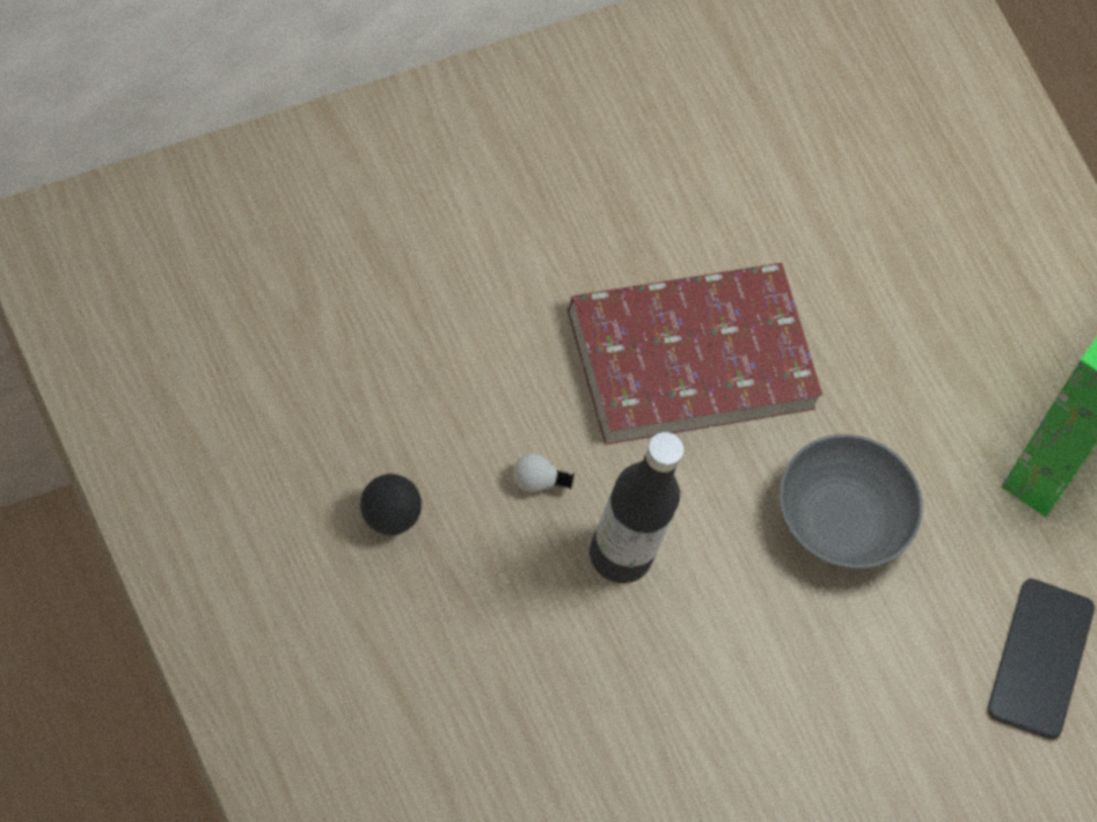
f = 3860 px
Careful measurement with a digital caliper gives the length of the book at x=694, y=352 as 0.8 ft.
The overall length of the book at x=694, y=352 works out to 0.8 ft.
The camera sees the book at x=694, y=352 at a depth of 13.4 ft.
